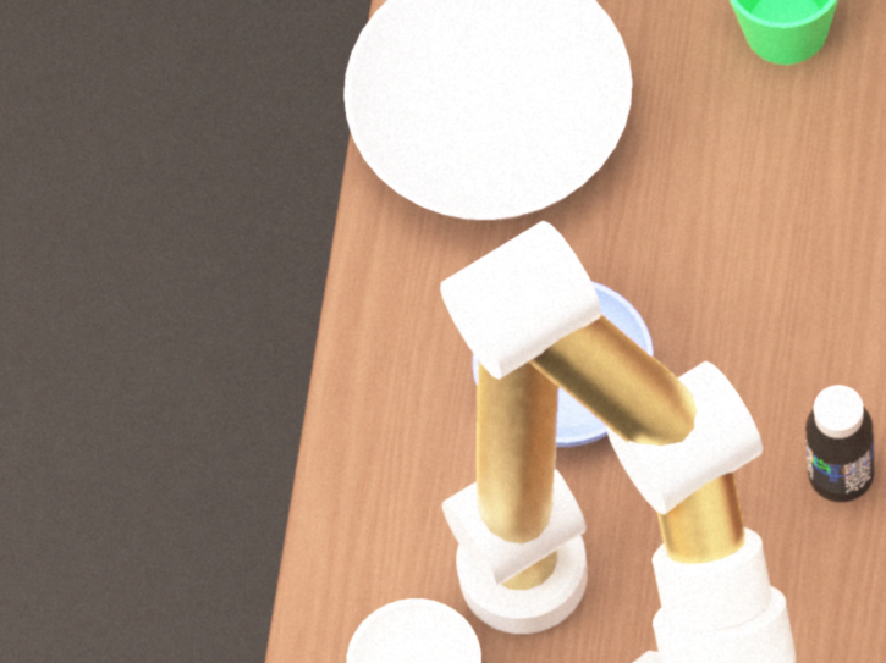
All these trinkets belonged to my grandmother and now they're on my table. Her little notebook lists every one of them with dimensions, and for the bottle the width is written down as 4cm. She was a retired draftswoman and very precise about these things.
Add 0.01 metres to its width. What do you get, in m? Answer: 0.05 metres
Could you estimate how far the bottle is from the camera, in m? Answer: 3.88 metres
